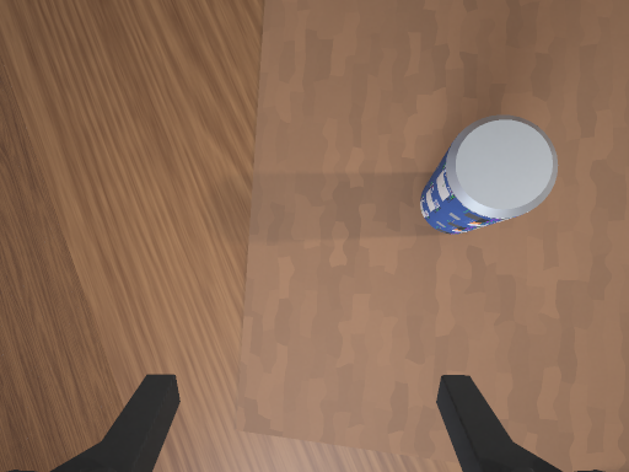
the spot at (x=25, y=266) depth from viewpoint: 122 centimeters
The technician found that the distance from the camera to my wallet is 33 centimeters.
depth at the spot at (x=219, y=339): 35 centimeters
